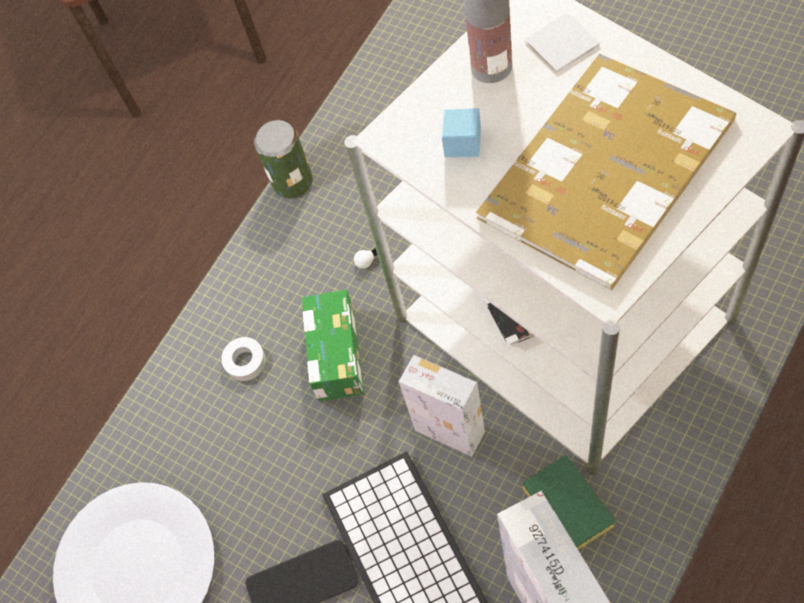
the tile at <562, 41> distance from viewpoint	1107mm
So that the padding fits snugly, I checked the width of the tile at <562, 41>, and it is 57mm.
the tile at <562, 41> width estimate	57mm
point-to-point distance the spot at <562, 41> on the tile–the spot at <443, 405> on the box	439mm
